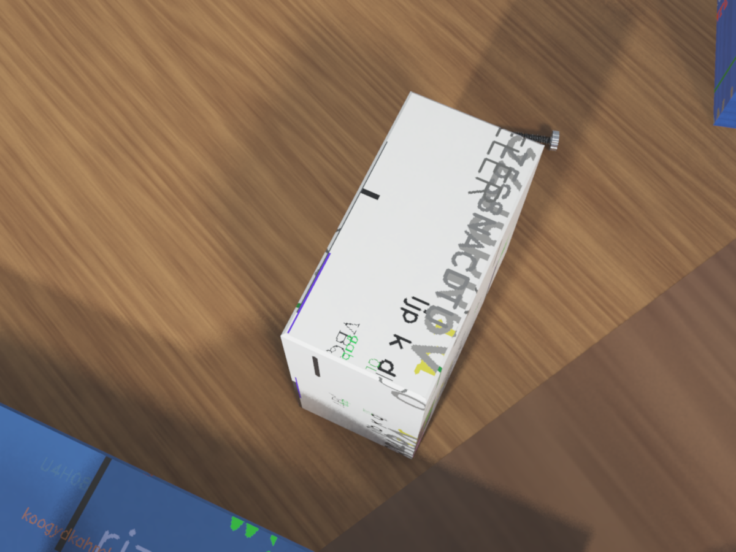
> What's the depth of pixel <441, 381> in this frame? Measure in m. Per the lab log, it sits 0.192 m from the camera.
0.192
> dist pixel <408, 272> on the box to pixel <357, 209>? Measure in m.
0.016
